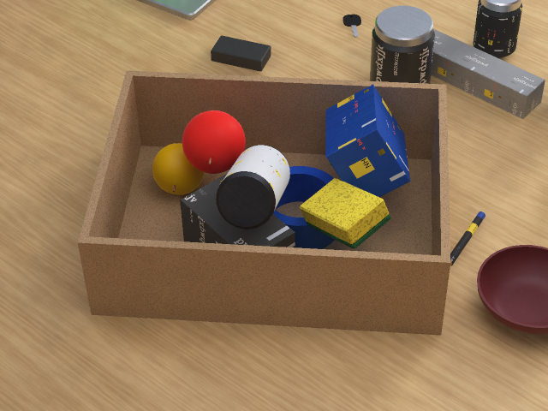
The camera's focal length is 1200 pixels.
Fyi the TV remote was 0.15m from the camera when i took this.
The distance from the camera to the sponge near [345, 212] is 1.3m.
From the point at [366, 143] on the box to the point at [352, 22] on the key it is 0.4m.
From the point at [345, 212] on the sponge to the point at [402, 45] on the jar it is 0.3m.
